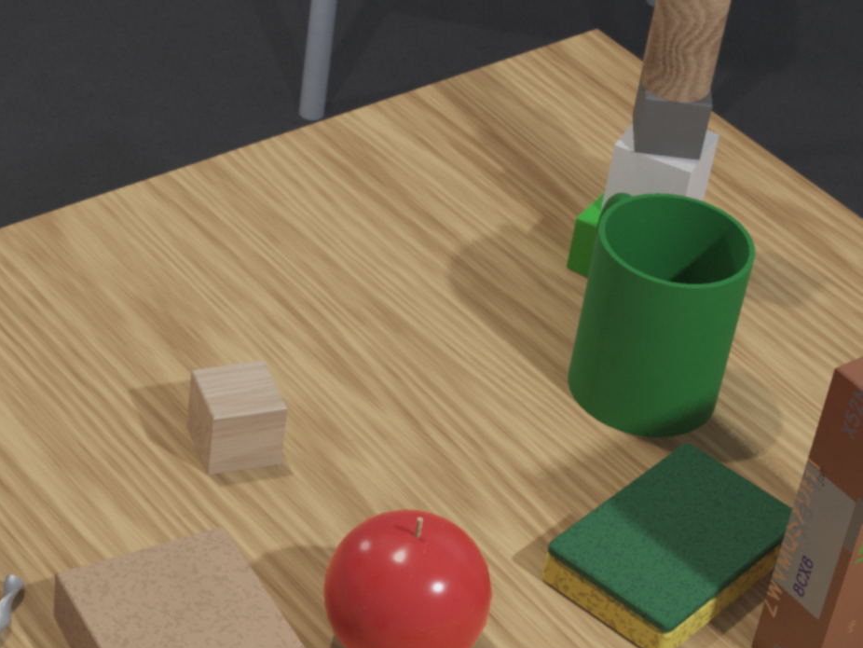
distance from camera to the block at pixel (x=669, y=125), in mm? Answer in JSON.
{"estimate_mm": 1291}
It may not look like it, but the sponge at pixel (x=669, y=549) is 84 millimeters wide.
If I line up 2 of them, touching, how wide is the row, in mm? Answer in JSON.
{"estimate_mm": 168}
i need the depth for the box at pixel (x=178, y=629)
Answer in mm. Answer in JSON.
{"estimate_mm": 1142}
